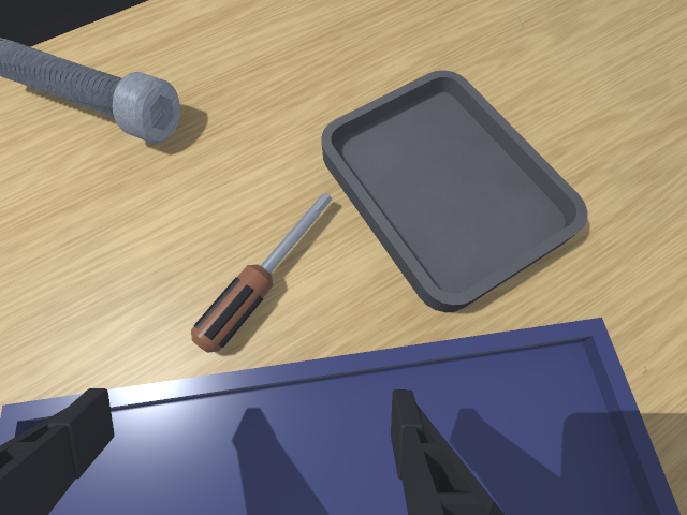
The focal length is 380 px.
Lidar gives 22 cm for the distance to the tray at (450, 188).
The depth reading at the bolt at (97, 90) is 22.2 cm.
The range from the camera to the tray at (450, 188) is 22 cm.
